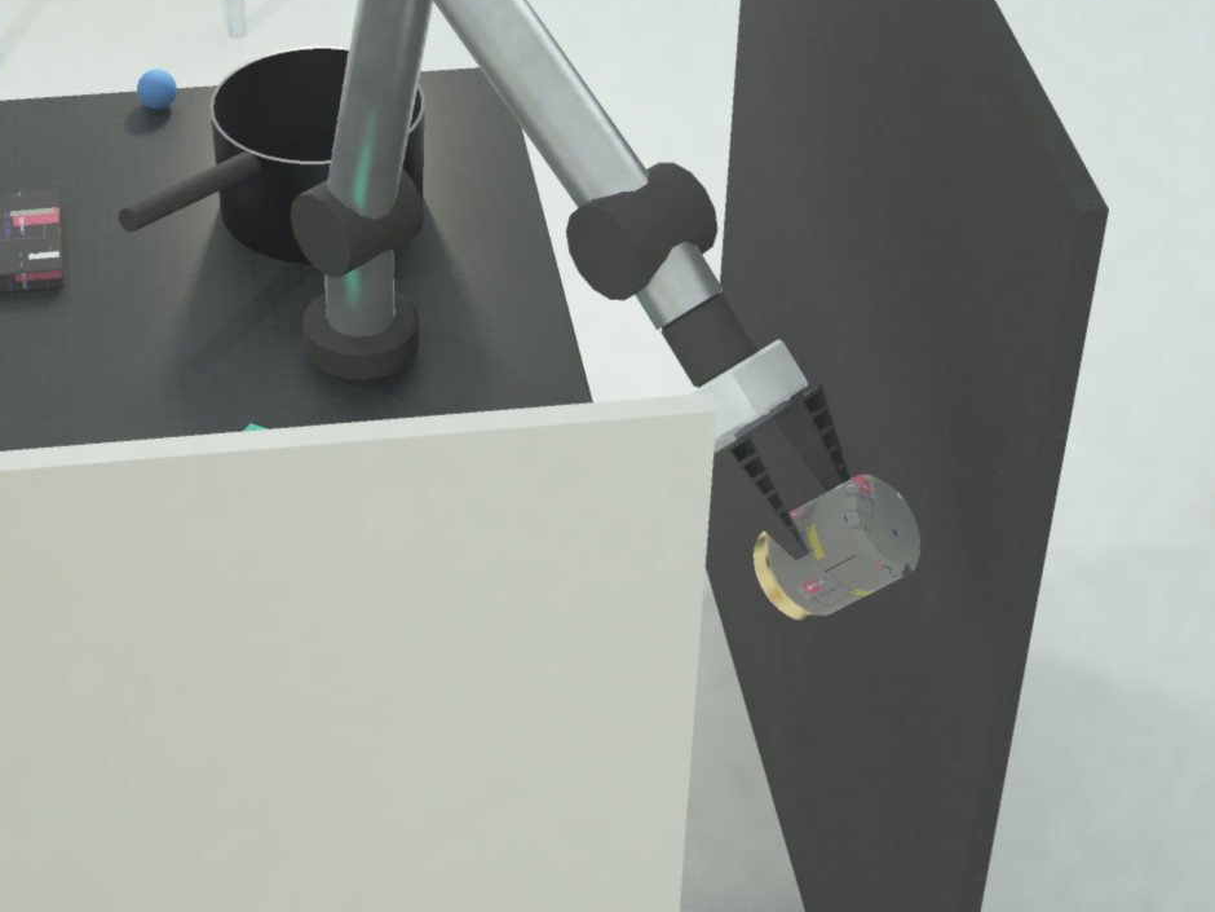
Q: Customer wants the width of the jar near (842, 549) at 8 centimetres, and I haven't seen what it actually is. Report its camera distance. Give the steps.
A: True size ≈ 7.9 cm
Opposite edges: (812, 501), (860, 597)
Apparent size = sqrt((860 - 812)^2 + (597 - 501)^2) = 107 px
Focal length ≈ 2670 px
Depth = focal length * true size / apparent size = 2670 * 7.9 / 107 = 197.1 cm
